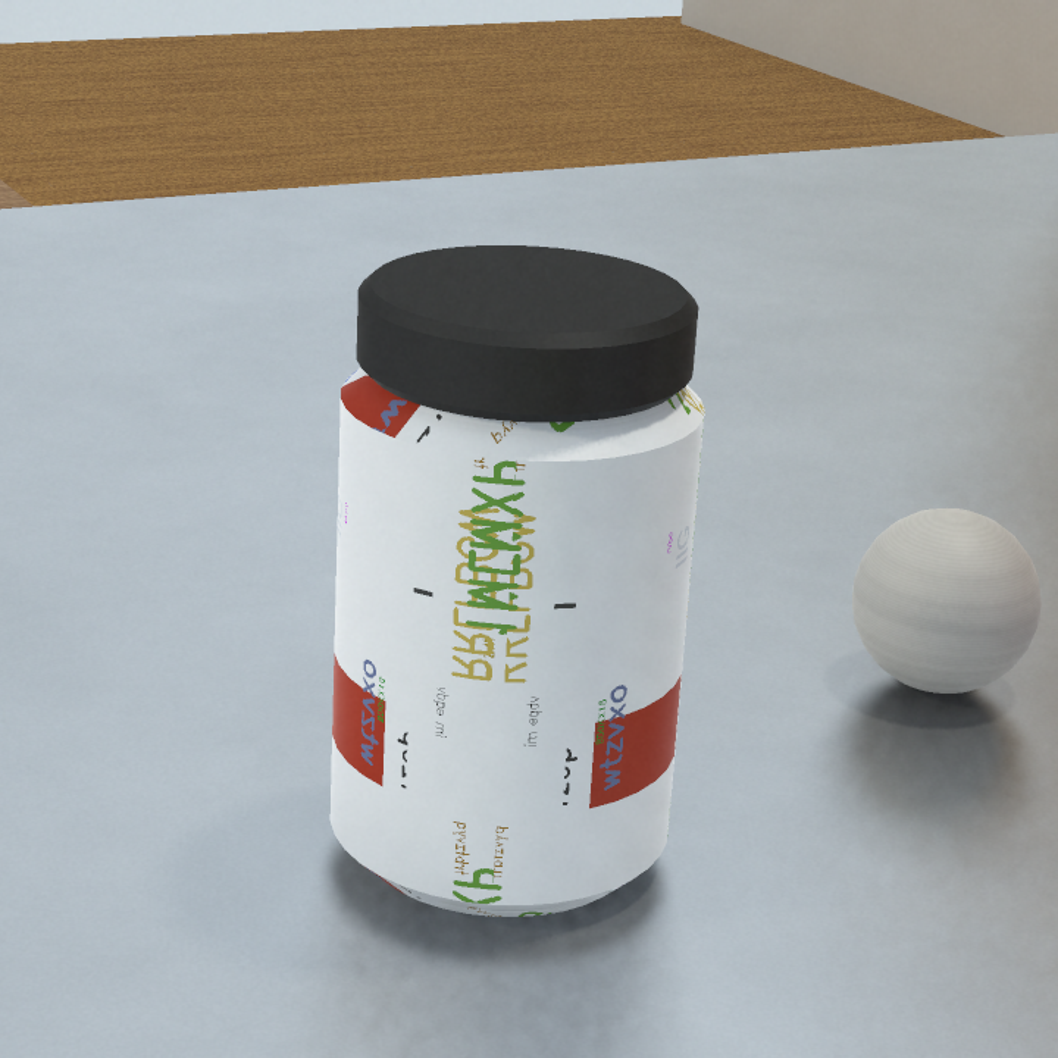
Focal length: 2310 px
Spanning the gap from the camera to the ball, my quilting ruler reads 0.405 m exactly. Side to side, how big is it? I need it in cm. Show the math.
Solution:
Depth ≈ 40.5 cm (your figure)
Edges: (853, 601), (1041, 601)
Size in the image = 1041 − 853 = 188 px
True size = depth × size in the image / focal length = 40.5 × 188 / 2310 = 3.3 cm
